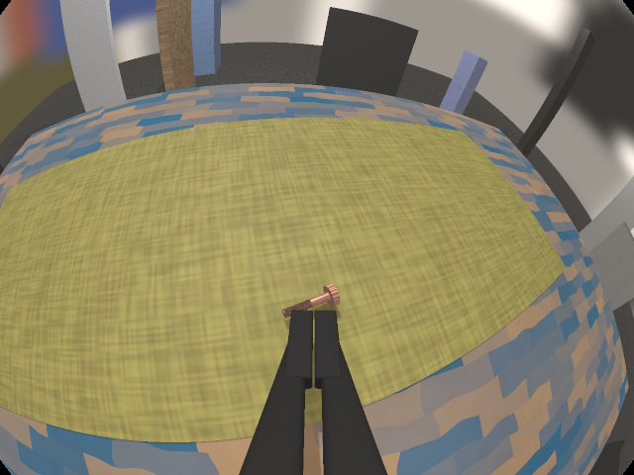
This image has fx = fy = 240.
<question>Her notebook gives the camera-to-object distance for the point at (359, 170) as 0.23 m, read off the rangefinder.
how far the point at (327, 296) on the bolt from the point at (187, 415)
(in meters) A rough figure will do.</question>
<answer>0.11 m</answer>
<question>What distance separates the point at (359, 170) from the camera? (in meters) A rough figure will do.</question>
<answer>0.23 m</answer>
